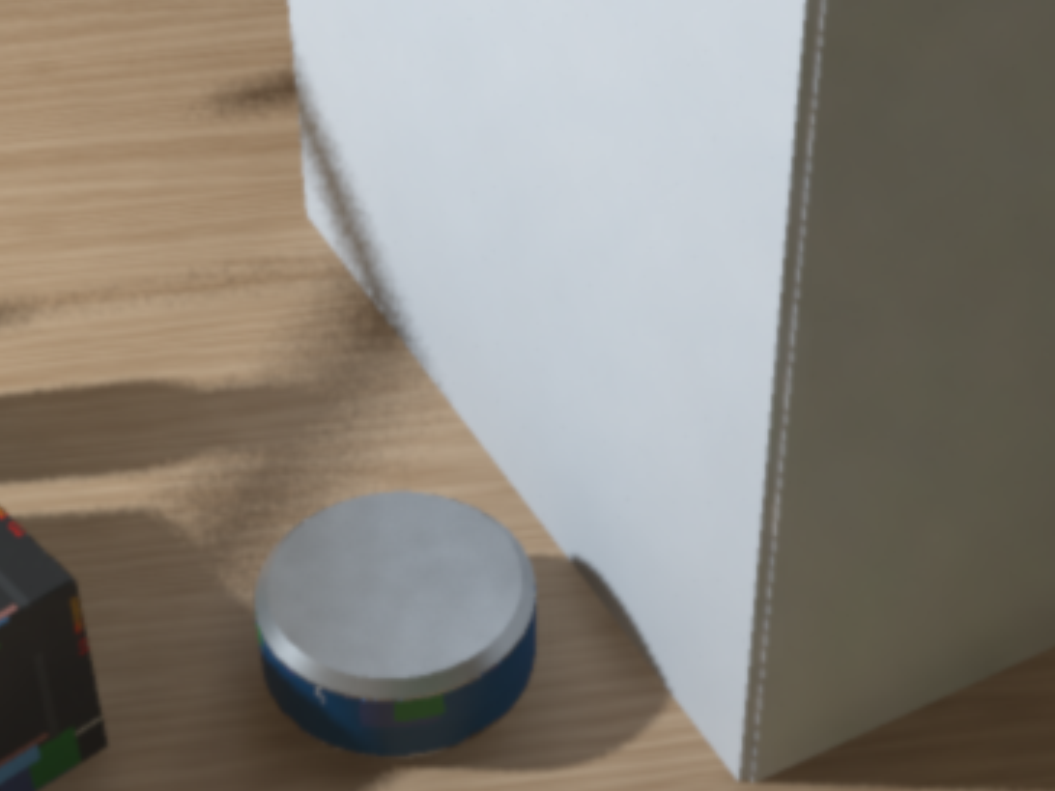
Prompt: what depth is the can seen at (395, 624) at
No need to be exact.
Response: 27 inches

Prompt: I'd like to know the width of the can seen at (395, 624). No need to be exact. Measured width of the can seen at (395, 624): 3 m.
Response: 3 m can't be right. It looks like about 3 inches.

